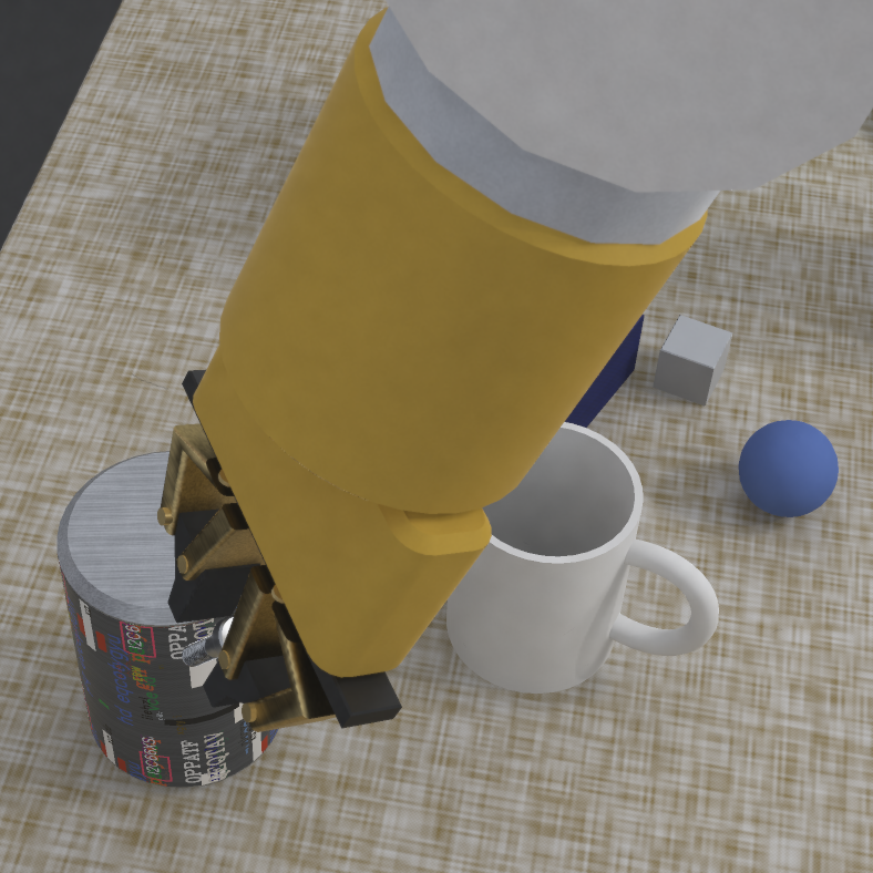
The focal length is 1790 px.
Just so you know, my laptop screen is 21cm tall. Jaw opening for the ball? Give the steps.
Depth ≈ 72.1 cm
Opposite edges: (753, 434), (822, 502)
Size in the image = √((822 - 753)² + (502 - 434)²) = 97 px
Physical size = depth · size in the image / focal length = 72.1 · 97 / 1790 = 3.9 cm
